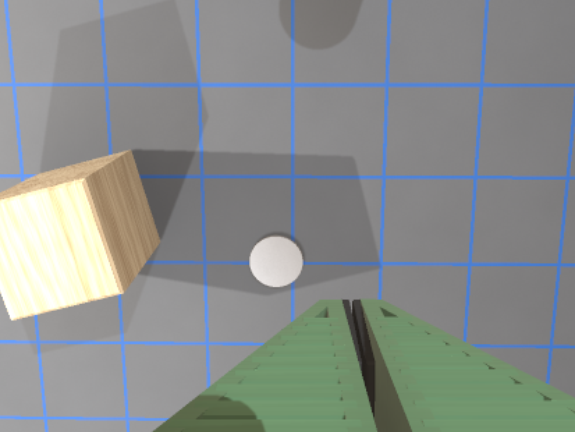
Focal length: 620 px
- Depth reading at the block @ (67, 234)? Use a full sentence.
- Relative to the camera, the block @ (67, 234) sits at a depth of 225 mm.
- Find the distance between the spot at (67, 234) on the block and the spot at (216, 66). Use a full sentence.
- Measured in 3D, the distance from the spot at (67, 234) on the block to the spot at (216, 66) is 98 mm.
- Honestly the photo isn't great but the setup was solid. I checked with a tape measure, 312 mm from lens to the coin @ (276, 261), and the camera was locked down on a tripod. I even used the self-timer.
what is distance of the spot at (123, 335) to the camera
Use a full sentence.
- The distance from the camera to the spot at (123, 335) is 327 mm.
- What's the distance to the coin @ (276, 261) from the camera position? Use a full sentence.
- The coin @ (276, 261) has a depth from the camera of 312 mm.
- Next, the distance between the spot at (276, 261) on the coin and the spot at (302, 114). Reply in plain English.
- Straight-line distance, the spot at (276, 261) on the coin to the spot at (302, 114): 74 mm.
